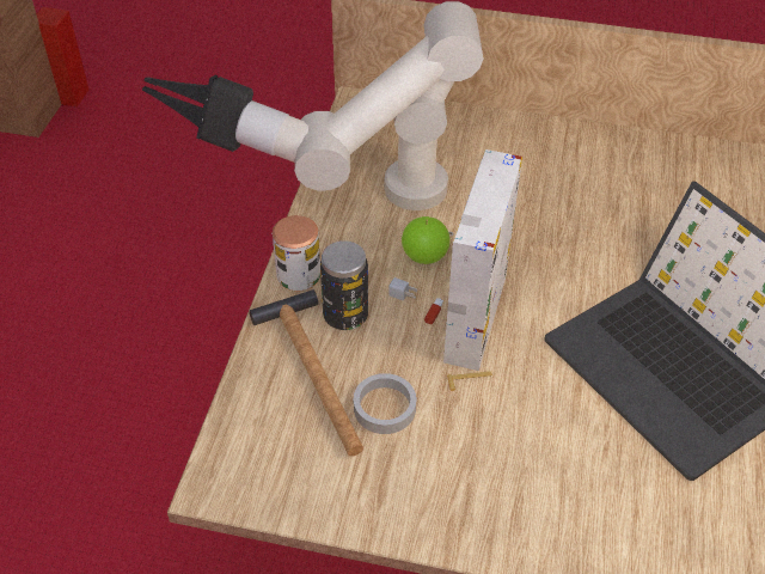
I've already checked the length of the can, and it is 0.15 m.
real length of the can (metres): 0.15
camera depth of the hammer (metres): 1.9
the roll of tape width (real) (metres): 0.11
